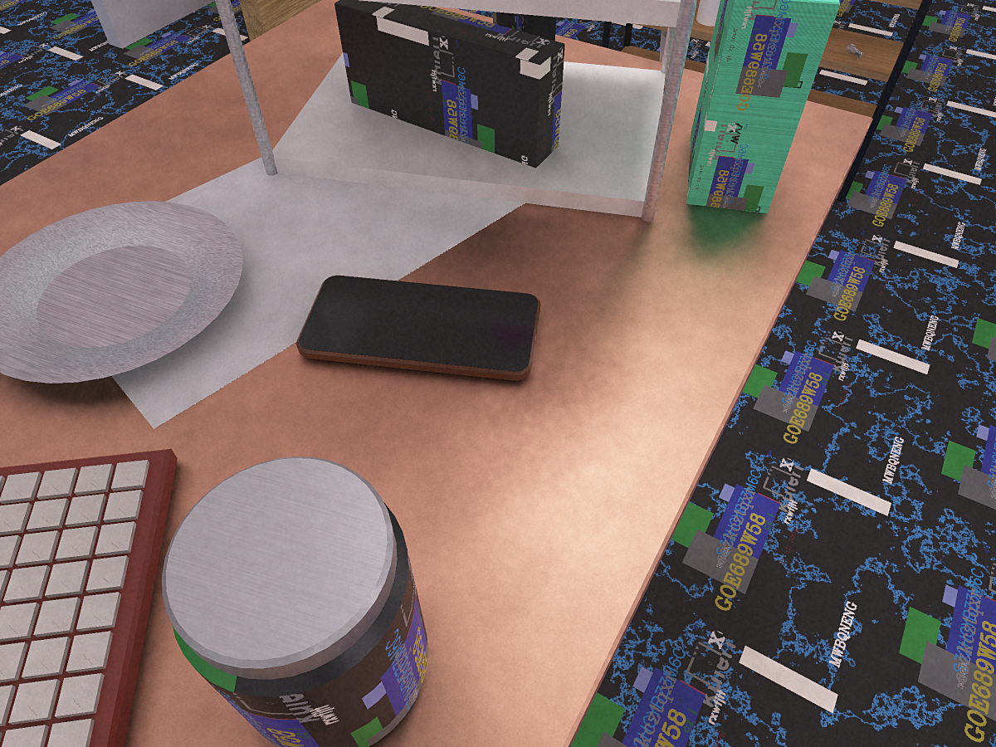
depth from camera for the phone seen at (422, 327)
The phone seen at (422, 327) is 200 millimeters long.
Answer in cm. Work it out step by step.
Physical size = 20.0 cm (given)
Endpoints: (308, 314), (535, 338)
Size in pixels = √((535 − 308)² + (338 − 314)²) = 228 px
Focal length ≈ 720 px
Distance = focal length × physical size / size in pixels = 720 × 20.0 / 228 = 63.2 cm
